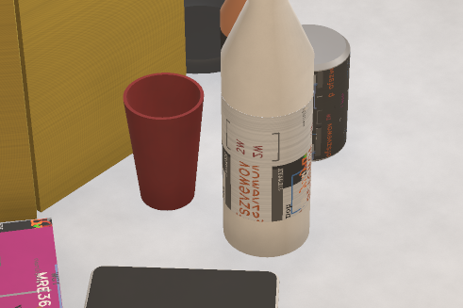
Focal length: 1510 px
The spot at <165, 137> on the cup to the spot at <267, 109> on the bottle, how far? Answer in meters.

Approximately 0.12 m

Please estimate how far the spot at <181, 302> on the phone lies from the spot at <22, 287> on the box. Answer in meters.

Approximately 0.13 m

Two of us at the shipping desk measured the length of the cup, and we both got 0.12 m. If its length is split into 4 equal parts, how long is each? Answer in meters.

0.03 m

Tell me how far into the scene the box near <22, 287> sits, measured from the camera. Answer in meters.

Approximately 1.2 m

